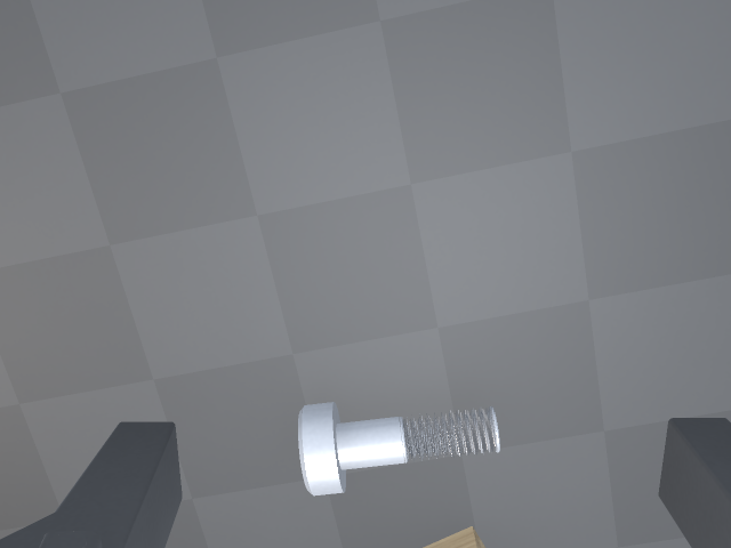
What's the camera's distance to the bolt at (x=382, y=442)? 12.8 cm
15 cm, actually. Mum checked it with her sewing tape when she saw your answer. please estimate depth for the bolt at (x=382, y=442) 15 cm
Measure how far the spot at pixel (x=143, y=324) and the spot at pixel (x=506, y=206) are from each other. 7.6 cm
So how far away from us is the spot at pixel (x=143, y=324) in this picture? 15.6 cm
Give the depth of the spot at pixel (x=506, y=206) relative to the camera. 14.8 cm
